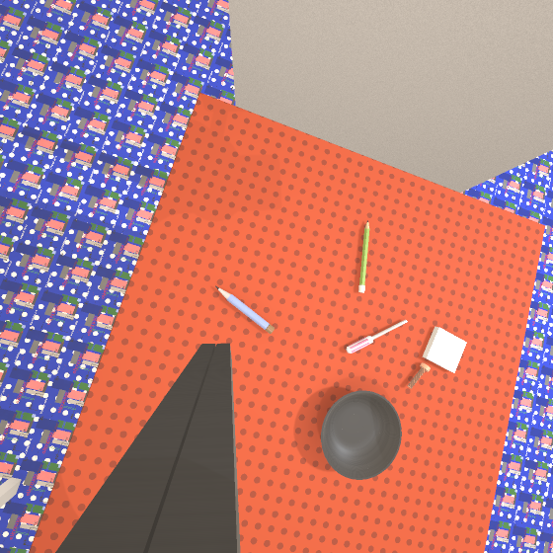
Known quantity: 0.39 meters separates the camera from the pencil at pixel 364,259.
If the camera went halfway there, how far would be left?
0.195 meters.
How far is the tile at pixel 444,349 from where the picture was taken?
0.397 meters.
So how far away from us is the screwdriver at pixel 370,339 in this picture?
0.379 meters.
